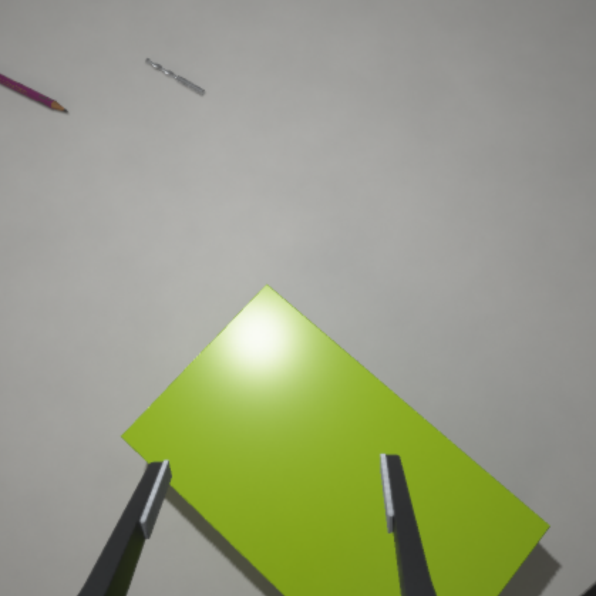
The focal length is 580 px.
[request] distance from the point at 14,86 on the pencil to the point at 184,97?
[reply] 145 mm
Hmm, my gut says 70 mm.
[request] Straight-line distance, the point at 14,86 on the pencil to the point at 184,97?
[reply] 145 mm
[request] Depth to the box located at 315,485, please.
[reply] 349 mm
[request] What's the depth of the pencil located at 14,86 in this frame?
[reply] 519 mm
